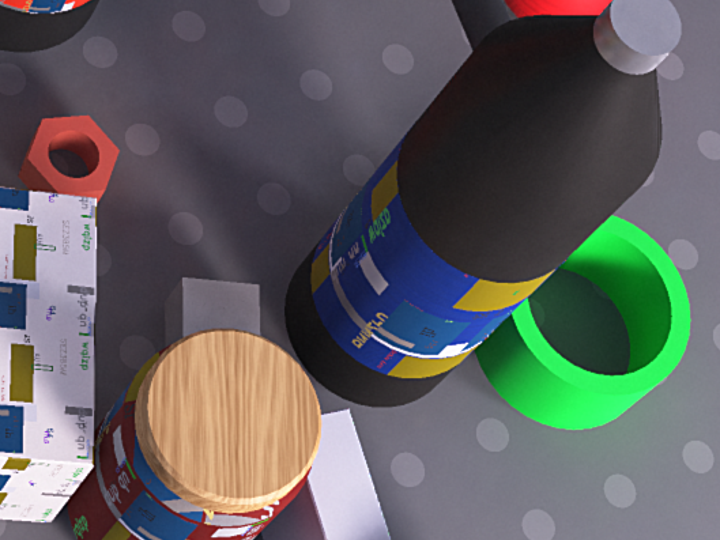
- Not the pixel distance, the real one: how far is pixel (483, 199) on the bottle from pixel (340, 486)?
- roughly 16.2 cm
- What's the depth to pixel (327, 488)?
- roughly 113.8 cm
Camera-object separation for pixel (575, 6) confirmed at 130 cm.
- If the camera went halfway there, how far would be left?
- 65 cm
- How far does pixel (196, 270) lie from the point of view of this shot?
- roughly 122.4 cm
